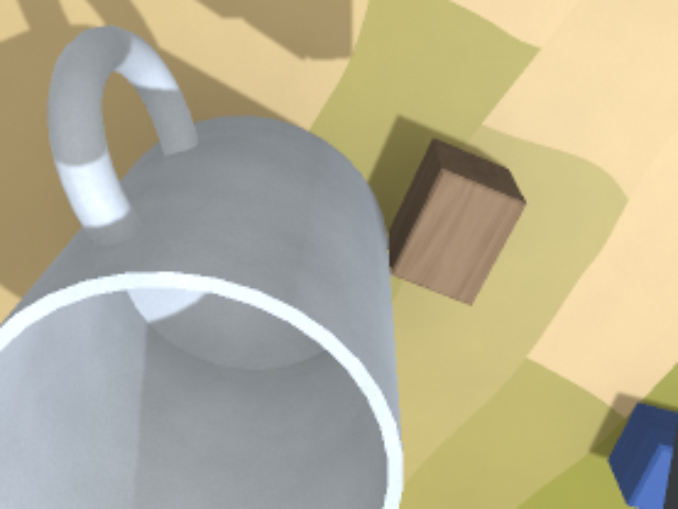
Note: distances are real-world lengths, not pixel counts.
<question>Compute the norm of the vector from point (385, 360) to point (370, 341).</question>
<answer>about 0.007 meters</answer>
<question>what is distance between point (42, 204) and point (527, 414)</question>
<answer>about 0.174 meters</answer>
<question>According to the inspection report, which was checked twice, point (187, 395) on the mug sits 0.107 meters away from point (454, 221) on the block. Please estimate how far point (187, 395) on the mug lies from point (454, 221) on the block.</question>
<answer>0.107 meters</answer>
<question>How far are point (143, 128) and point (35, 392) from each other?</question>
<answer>about 0.095 meters</answer>
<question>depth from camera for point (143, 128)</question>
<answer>about 0.264 meters</answer>
